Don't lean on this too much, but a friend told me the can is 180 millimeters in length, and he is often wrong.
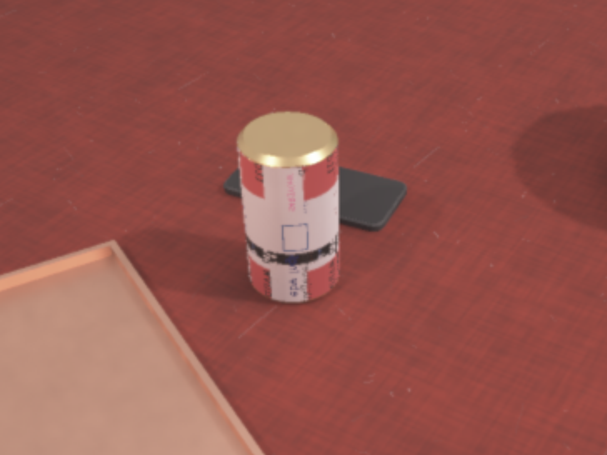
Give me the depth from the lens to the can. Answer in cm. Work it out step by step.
Real span ≈ 13.2 cm
Opposite edges: (287, 112), (287, 302)
Apparent span = 302 − 112 = 190 px
Focal length ≈ 950 px
Depth = focal length × real span ÷ apparent span = 950 × 13.2 ÷ 190 = 66.0 cm
